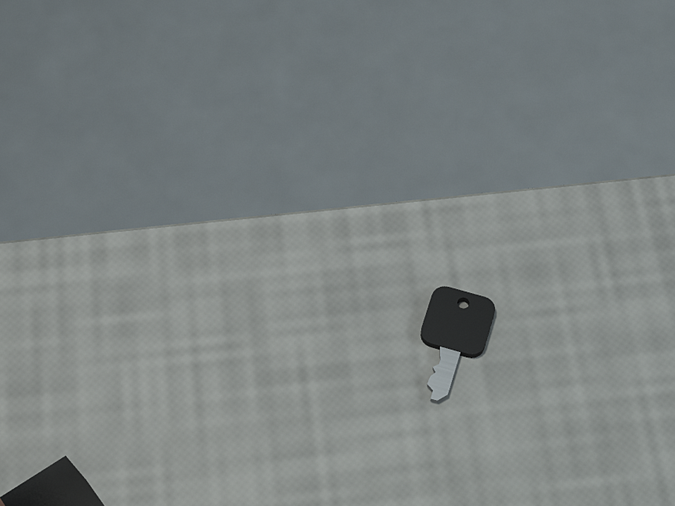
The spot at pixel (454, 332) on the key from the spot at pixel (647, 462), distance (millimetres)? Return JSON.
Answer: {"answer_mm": 75}
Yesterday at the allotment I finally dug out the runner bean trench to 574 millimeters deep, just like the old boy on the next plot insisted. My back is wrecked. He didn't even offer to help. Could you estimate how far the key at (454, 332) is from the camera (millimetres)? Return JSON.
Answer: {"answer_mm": 479}
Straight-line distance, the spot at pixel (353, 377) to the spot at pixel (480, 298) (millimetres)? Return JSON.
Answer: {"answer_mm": 50}
